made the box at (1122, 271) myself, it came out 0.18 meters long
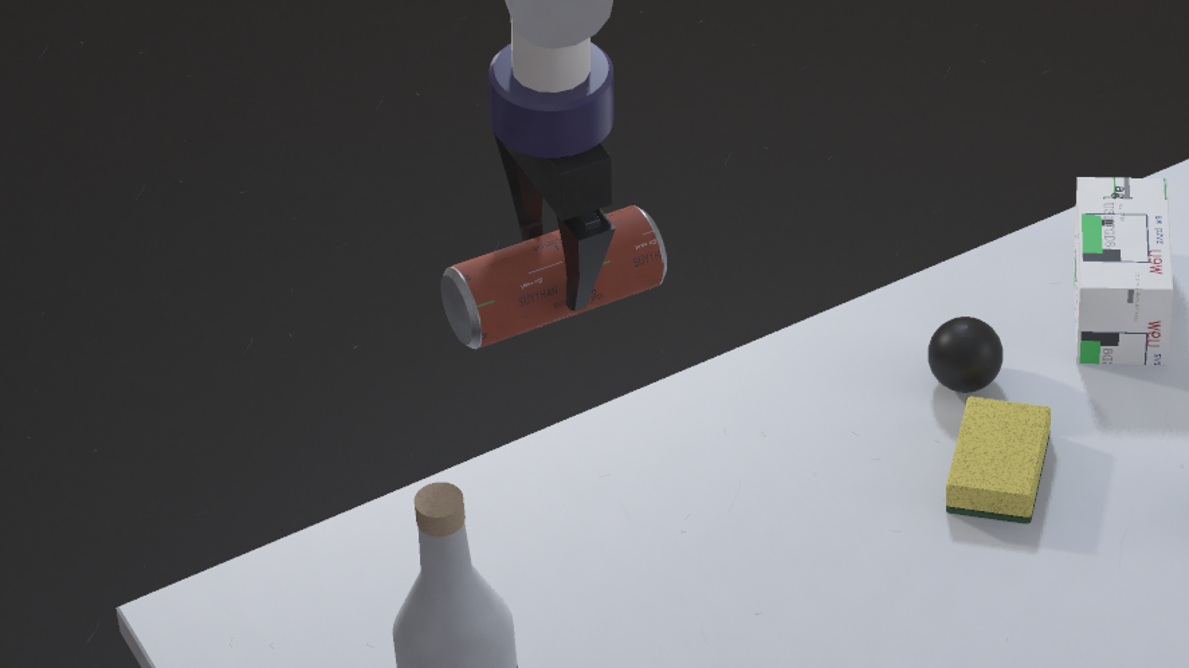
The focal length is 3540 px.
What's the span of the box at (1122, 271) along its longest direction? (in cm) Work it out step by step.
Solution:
Physical size ≈ 18.0 cm (your figure)
Answer: 18.0 cm
